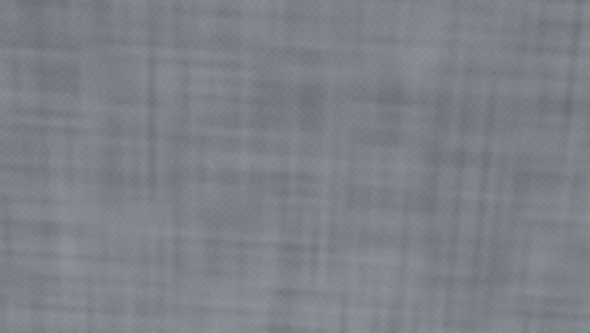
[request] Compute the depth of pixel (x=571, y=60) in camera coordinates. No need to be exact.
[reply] 26 cm
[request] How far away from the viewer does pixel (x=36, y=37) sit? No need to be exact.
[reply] 27 cm
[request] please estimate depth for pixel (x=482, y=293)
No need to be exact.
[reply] 28 cm
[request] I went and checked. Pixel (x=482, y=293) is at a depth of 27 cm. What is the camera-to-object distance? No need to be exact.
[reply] 27 cm
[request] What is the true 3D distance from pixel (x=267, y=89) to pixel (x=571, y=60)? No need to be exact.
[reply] 8 cm
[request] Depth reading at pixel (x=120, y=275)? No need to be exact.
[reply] 28 cm
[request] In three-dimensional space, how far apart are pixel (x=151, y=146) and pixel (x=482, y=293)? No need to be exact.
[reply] 10 cm
